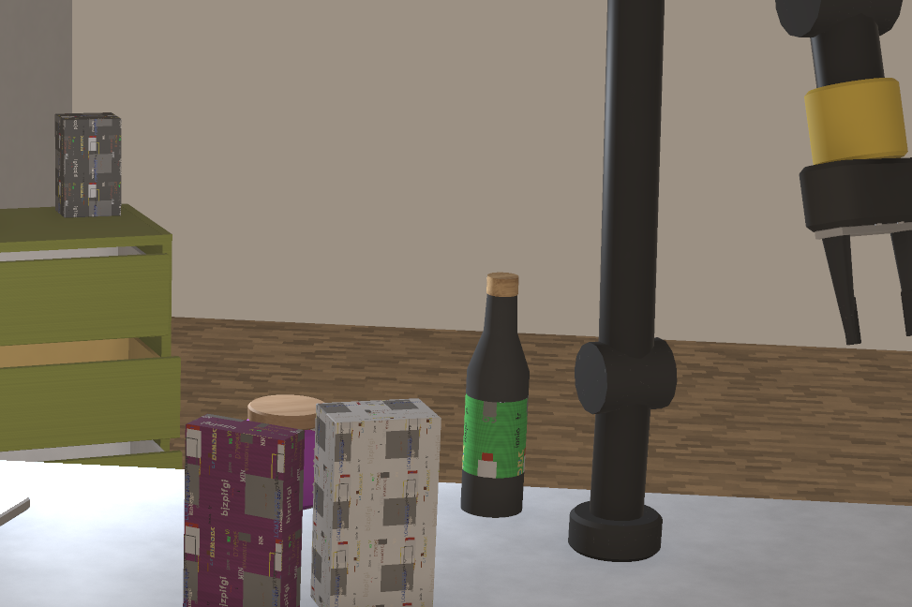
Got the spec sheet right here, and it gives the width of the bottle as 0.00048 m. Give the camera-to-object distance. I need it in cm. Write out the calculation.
0.00048 m can't be right, so I'll go by the picture.
True span ≈ 5.9 cm
Endpoints: (466, 393), (528, 396)
Apparent span = sqrt((528 - 466)^2 + (396 - 393)^2) = 62 px
Focal length ≈ 2440 px
Distance = focal length * true span / apparent span = 2440 * 5.9 / 62 = 232.2 cm
